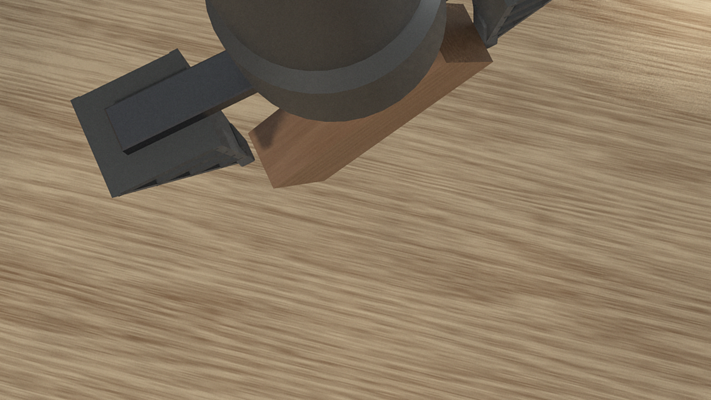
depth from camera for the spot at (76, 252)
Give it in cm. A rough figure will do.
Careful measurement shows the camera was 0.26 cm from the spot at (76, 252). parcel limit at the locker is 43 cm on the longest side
0.26 cm can't be right. It looks like about 63 cm.
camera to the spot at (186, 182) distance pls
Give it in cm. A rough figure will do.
66 cm
